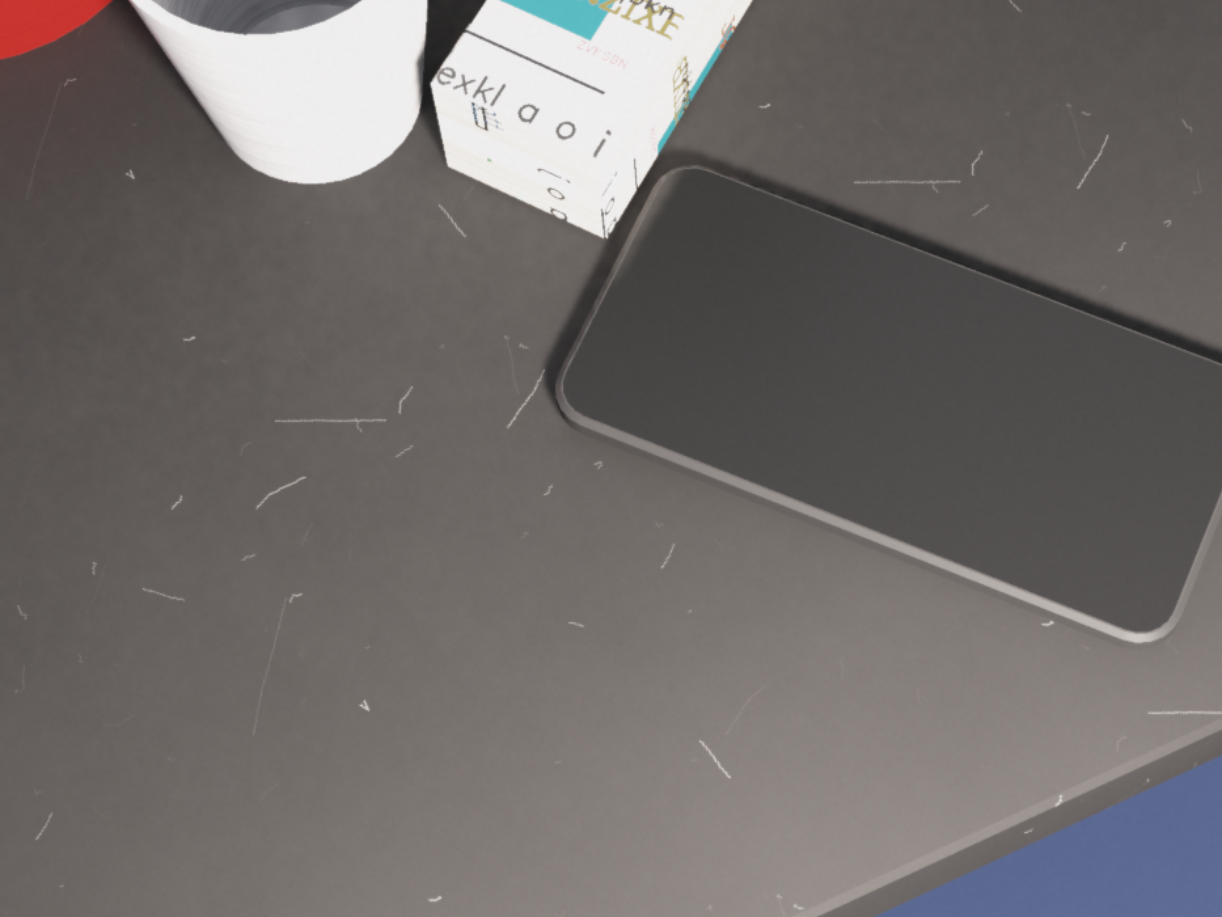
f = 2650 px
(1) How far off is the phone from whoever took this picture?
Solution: roughly 640mm
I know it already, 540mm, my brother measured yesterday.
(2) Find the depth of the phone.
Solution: 540mm
